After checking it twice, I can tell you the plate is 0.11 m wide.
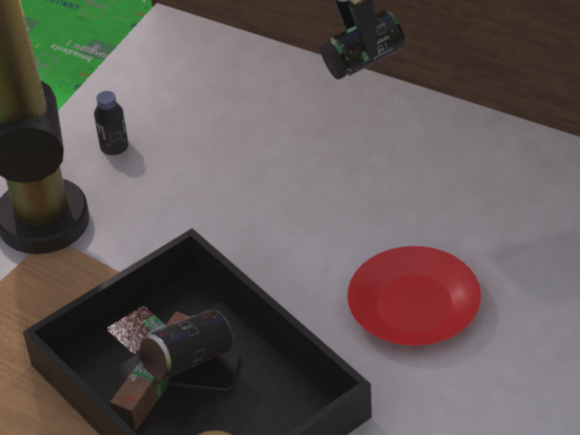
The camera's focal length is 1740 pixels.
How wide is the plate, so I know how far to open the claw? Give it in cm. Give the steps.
Real span = 11.0 cm (as stated)
No estimate is needed, so the answer is 11.0 cm.
